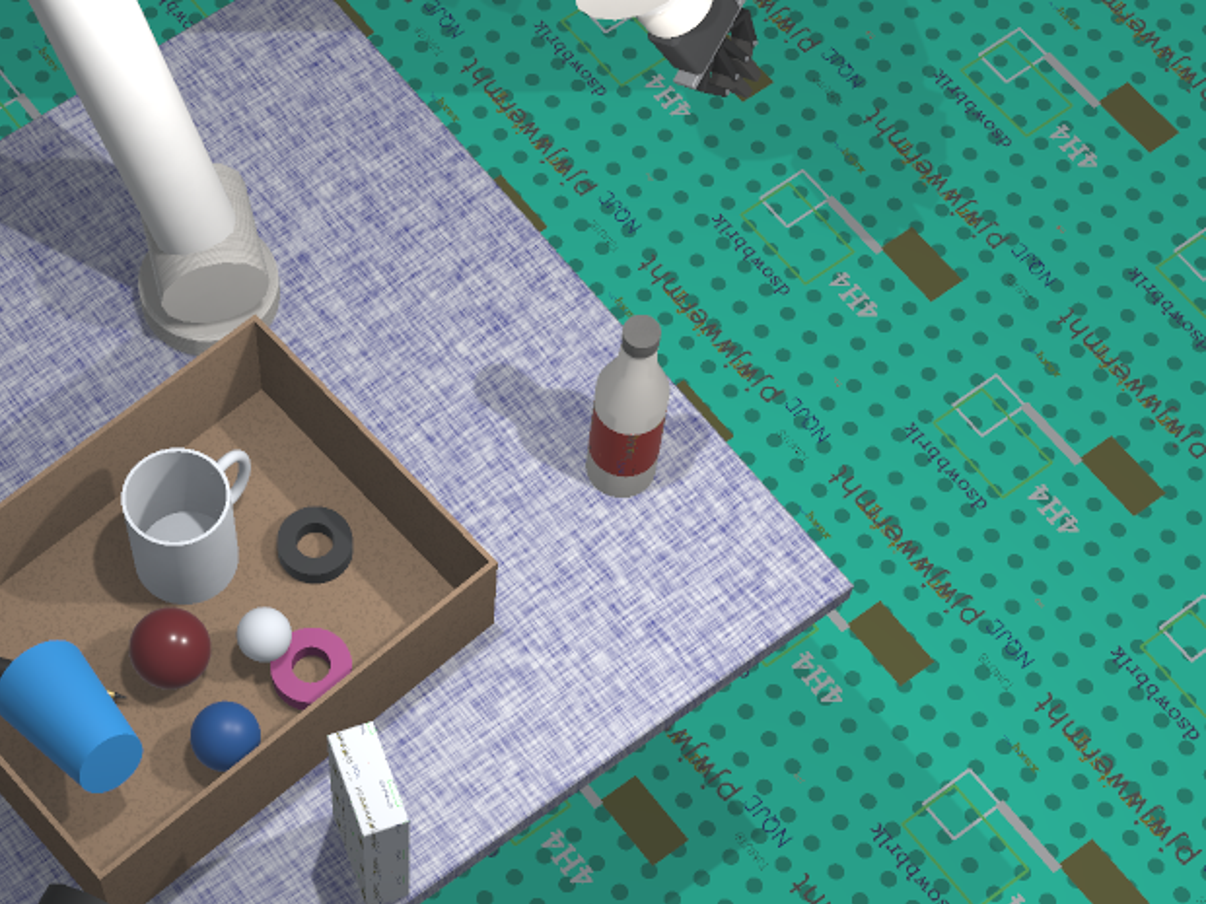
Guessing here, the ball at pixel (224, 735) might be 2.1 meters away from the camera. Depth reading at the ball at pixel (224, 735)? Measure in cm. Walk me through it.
Physical size ≈ 5.5 cm
Edge pixels: (199, 759), (248, 709)
Size in the image = √((248 - 199)² + (759 - 709)²) = 70 px
Focal length ≈ 2720 px
Distance from the camera = focal length · physical size / size in the image = 2720 · 5.5 / 70 = 213.7 cm
